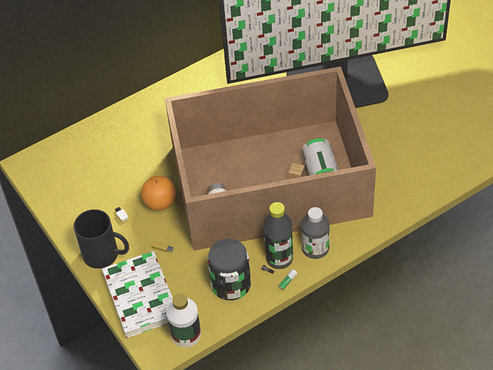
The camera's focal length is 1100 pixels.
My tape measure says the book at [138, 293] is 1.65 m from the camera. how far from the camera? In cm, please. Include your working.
Distance = 165.0 cm (from the question)
Answer: 165.0 cm
